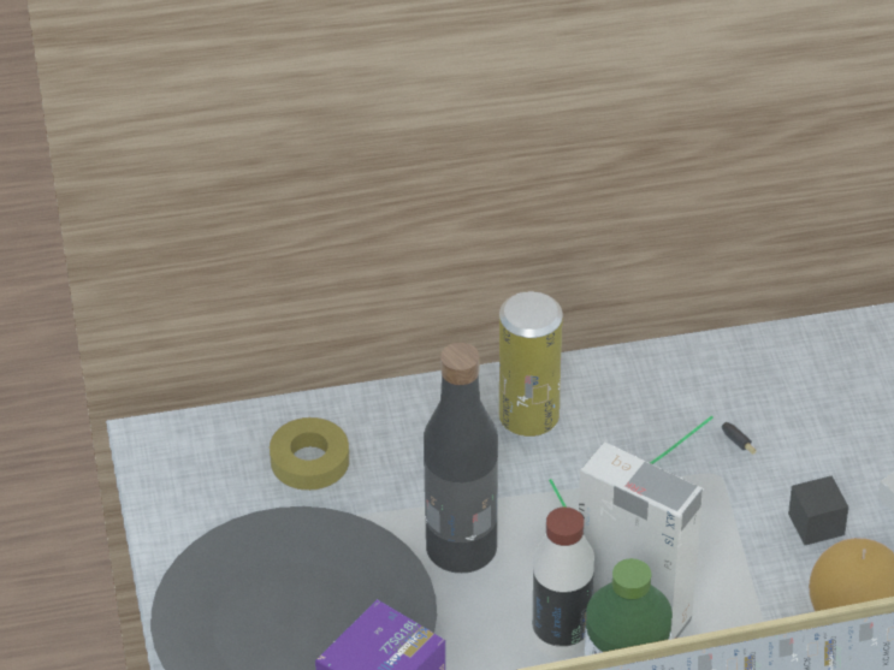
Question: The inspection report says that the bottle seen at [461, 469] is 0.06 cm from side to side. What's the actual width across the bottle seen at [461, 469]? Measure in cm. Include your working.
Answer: 0.06 cm can't be right, so I'll go by the picture.
Depth ~ 234.9 cm
Opposite edges: (424, 458), (497, 458)
Span in the image = 497 - 424 = 73 px
Focal length ~ 2920 px
Actual span = depth * span in the image / focal length = 234.9 * 73 / 2920 = 5.9 cm
